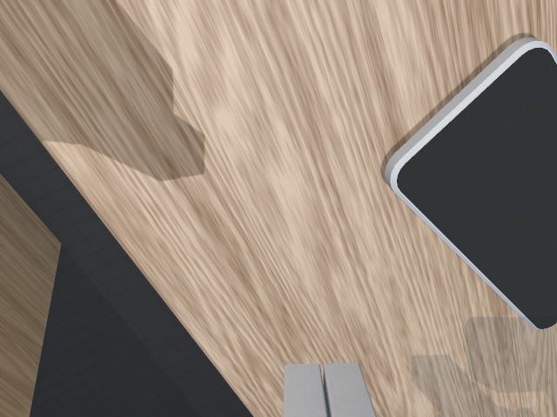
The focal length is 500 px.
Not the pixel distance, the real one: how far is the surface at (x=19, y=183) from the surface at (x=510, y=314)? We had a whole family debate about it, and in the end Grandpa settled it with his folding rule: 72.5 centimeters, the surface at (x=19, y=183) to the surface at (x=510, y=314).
72.5 centimeters
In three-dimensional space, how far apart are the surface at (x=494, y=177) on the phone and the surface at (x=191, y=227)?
About 10.5 centimeters
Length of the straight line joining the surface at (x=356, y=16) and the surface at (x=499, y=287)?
About 12.9 centimeters
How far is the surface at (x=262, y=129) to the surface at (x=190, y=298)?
About 6.7 centimeters
